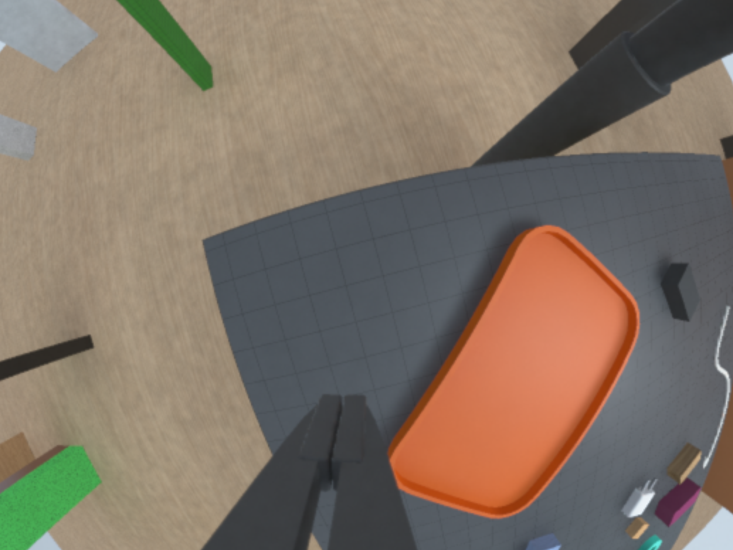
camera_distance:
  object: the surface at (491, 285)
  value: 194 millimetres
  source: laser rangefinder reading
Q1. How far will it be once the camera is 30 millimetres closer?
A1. 164 millimetres

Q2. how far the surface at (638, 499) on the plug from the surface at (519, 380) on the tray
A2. 292 millimetres

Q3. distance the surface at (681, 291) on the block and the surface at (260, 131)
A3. 1225 millimetres

